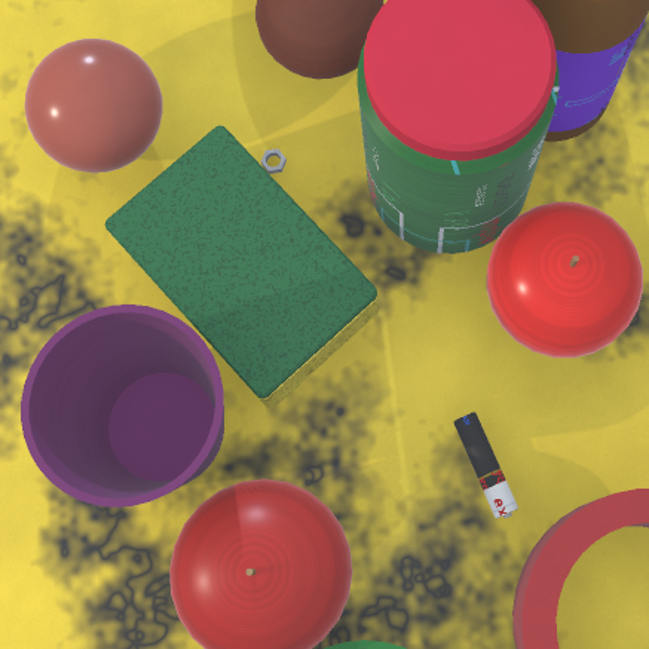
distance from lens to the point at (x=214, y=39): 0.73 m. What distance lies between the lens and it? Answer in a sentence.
The camera is separated from the point at (x=214, y=39) by 0.73 m.

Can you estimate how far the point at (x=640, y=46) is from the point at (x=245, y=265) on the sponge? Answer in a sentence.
The distance from the point at (x=245, y=265) on the sponge to the point at (x=640, y=46) is 0.248 m.

